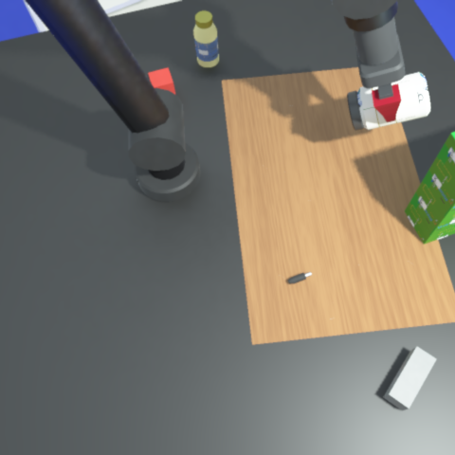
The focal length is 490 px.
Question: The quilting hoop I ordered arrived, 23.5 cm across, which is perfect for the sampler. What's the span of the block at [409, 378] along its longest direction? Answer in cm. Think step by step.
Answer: Distance ≈ 64.9 cm
Edge pixels: (394, 405), (425, 352)
Span in the image = √((425 − 394)² + (405 − 352)²) = 61 px
Real span = distance × span in the image / focal length = 64.9 × 61 / 490 = 8.1 cm
